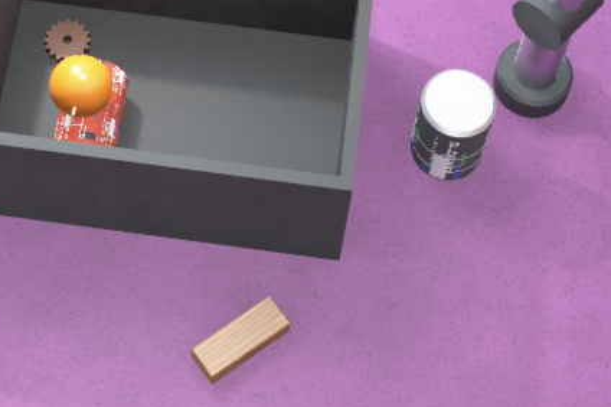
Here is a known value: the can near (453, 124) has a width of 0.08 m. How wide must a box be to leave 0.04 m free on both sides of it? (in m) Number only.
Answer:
0.16
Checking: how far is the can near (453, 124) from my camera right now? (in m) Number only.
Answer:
2.01
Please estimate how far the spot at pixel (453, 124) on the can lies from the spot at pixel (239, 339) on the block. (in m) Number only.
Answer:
0.33
